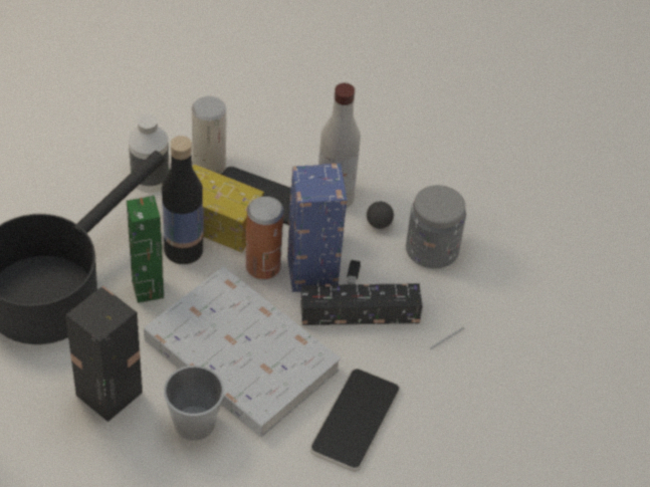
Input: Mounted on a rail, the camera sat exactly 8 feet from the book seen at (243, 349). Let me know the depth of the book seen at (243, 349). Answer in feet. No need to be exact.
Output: 8 feet.
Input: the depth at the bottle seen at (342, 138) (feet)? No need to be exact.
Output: Approximately 8 feet.
